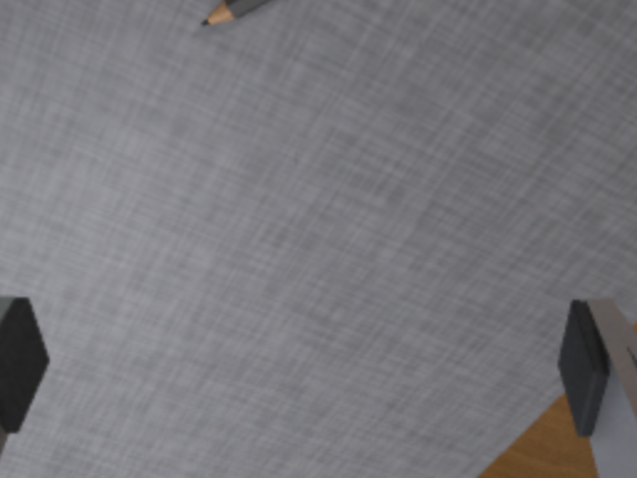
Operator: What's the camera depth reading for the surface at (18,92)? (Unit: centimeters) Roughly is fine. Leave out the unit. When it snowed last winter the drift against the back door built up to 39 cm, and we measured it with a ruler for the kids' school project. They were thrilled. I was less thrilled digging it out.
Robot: 33
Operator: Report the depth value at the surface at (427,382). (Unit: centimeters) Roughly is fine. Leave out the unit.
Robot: 45
